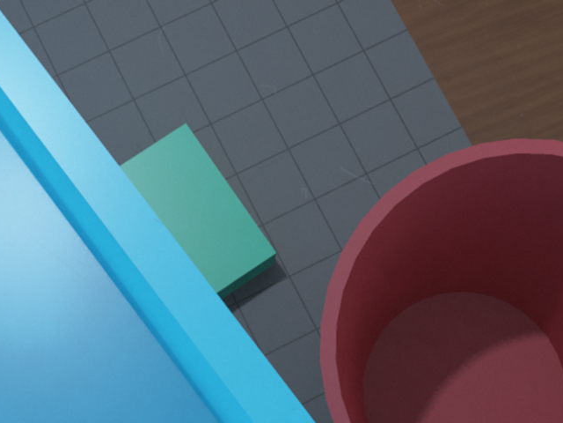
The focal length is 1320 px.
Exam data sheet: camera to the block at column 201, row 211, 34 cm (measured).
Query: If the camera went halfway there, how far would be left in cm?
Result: That would be 17 cm.
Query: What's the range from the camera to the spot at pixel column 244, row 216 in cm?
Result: 34 cm from the camera.
